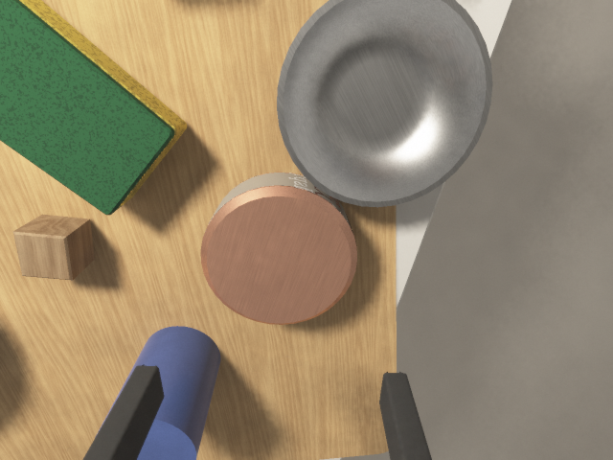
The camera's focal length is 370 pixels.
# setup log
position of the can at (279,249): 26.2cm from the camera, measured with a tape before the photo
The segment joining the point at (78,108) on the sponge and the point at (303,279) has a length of 18.1cm.
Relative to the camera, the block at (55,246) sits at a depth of 26.7cm.
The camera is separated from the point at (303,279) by 27.2cm.
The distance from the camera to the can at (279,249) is 26.2cm.
